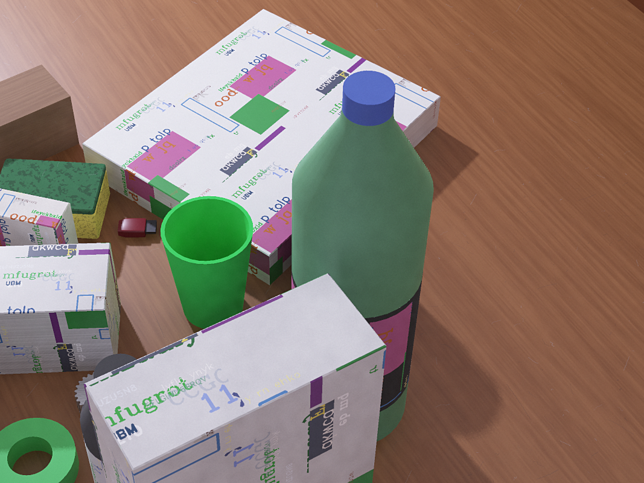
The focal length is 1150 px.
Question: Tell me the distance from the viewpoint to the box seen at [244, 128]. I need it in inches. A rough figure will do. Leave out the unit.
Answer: 40

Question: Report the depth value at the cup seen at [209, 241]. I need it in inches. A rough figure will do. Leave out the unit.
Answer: 36

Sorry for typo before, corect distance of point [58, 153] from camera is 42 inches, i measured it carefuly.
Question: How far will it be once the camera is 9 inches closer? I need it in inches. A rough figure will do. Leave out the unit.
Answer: 33

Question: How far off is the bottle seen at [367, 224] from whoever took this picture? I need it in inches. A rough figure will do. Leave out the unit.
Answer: 27

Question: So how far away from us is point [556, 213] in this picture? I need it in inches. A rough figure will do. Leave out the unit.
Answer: 40

